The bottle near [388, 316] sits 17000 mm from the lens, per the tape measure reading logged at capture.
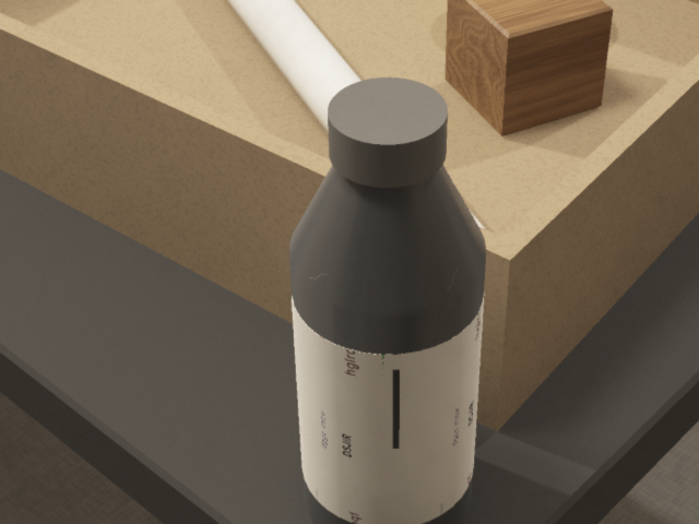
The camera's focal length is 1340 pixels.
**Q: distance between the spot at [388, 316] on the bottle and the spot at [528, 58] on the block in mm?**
I get 237 mm.

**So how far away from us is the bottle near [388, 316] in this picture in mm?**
17000 mm can't be right. It looks like about 343 mm.

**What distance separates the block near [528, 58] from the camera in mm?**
550 mm, roughly.

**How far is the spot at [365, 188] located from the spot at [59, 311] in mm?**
200 mm or so.

